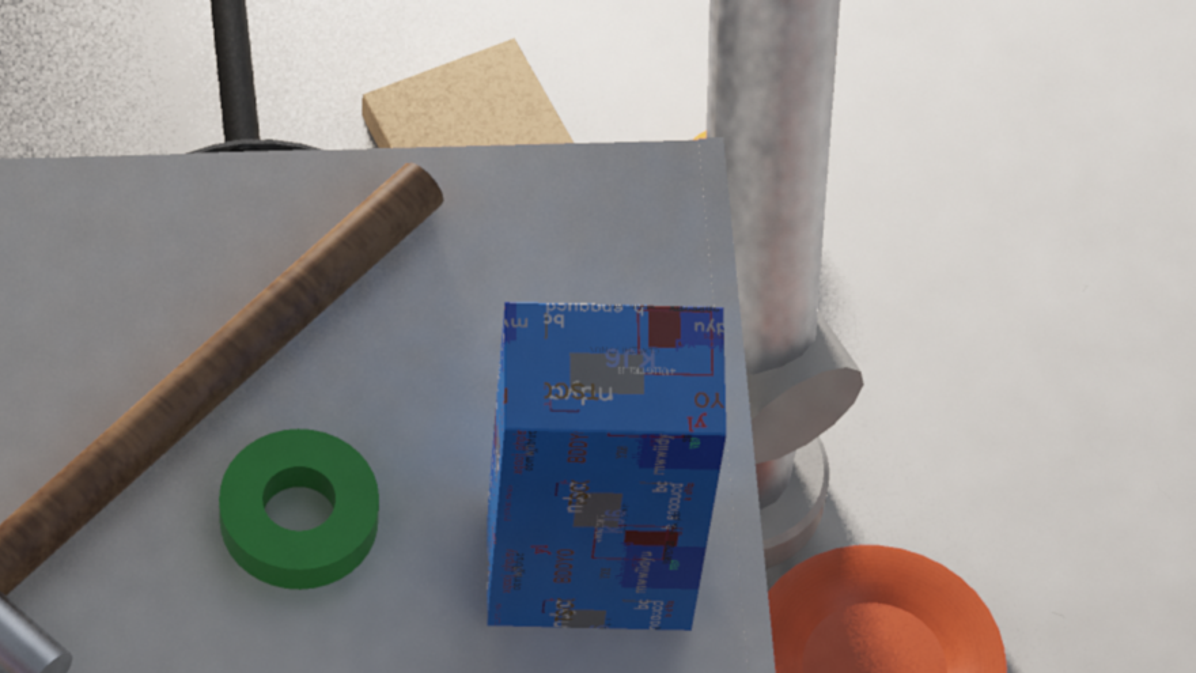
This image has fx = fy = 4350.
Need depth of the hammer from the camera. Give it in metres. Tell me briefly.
The hammer sits about 1.9 metres away.

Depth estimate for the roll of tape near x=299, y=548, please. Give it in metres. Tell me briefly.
It's roughly 1.88 metres from the lens.

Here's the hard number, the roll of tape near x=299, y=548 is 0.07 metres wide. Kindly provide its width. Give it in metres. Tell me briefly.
The stated value is 0.07 metres.

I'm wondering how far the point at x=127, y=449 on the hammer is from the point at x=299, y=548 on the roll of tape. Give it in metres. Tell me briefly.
I get 0.09 metres.

